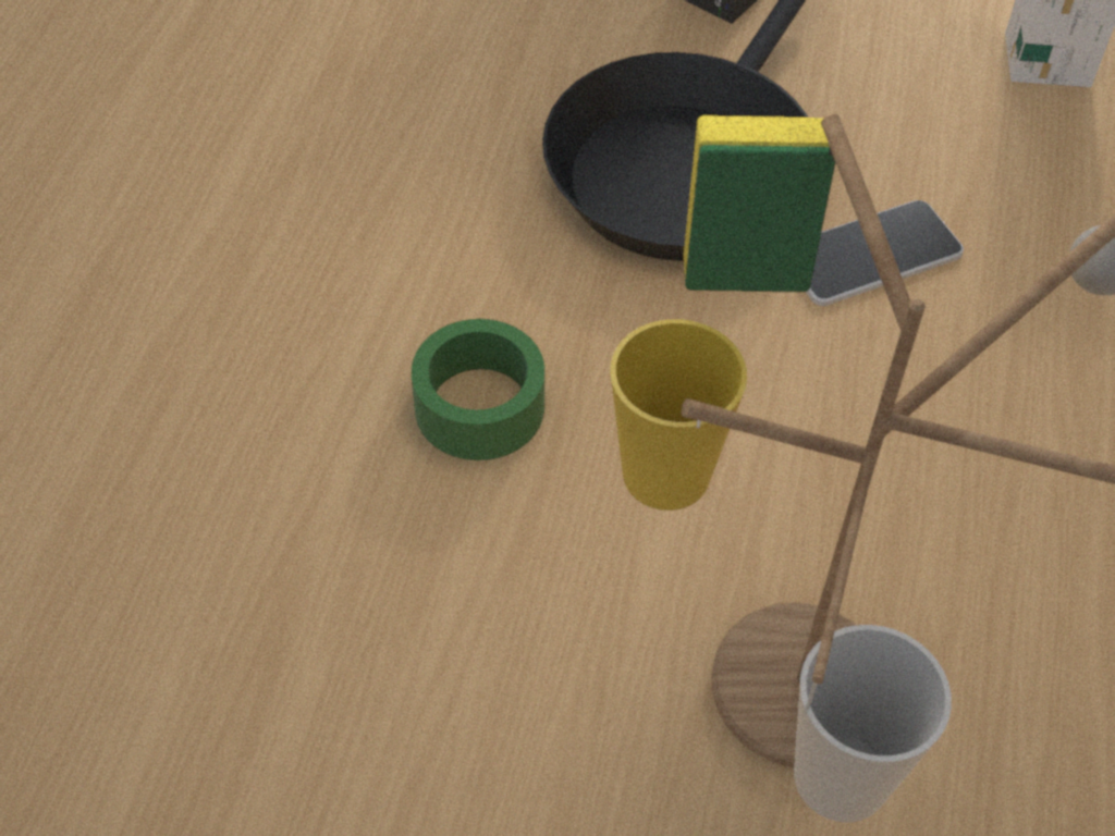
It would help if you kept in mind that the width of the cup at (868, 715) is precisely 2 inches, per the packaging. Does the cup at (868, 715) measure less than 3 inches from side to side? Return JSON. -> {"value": true}
